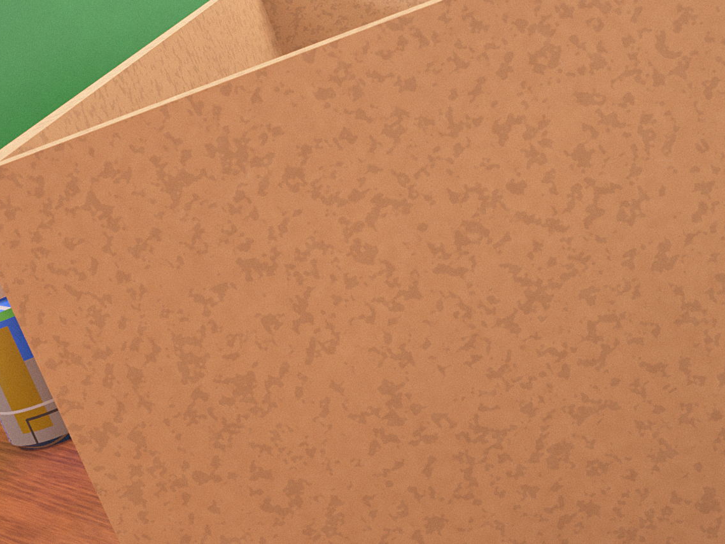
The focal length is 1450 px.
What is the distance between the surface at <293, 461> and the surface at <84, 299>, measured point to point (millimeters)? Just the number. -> 77
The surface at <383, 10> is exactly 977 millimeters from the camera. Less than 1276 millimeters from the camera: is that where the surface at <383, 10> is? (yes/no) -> yes
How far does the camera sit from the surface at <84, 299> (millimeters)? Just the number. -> 415
